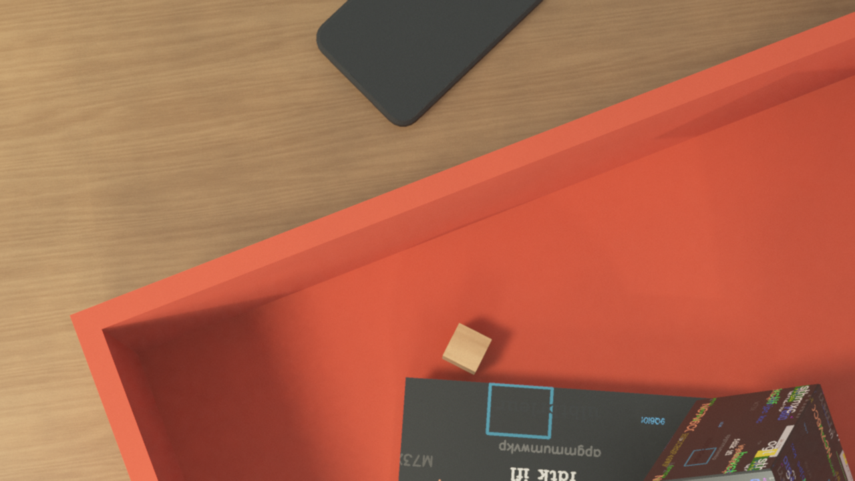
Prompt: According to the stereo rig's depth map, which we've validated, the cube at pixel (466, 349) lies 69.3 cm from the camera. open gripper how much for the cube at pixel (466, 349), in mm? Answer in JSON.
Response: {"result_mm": 13}

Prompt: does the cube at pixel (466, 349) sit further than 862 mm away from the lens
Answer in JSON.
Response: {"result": false}

